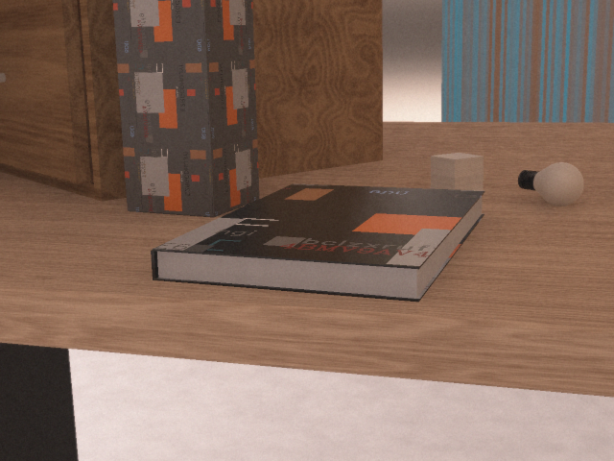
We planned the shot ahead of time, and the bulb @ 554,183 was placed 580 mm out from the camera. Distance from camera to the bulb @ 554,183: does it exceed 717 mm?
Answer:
No
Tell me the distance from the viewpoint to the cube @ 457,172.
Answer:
Approx. 634 mm
